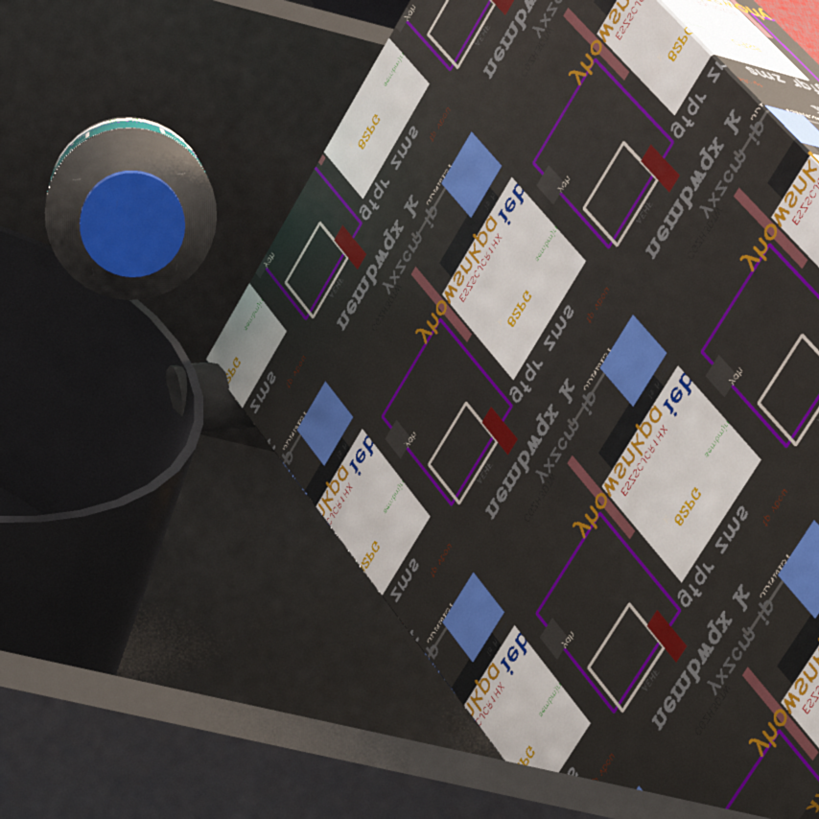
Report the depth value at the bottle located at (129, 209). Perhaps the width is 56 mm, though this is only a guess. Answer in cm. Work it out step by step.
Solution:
Actual span ≈ 5.0 cm
Edges: (45, 208), (216, 208)
Span in pixels = 216 − 45 = 171 px
Focal length ≈ 3560 px
Distance from the camera = focal length × actual span ÷ span in pixels = 3560 × 5.0 ÷ 171 = 104.1 cm
